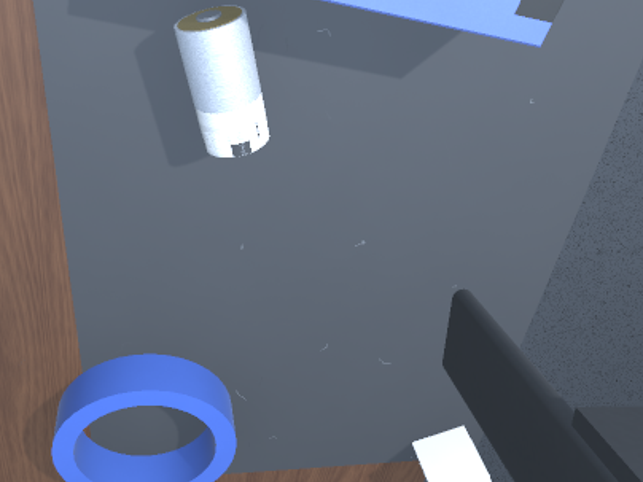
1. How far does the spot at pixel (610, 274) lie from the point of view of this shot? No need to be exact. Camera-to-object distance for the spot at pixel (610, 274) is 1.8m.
1.8m.
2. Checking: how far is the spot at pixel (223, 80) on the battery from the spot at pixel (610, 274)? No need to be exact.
1.79m.
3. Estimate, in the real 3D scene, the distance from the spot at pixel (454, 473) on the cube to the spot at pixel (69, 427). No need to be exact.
0.23m.
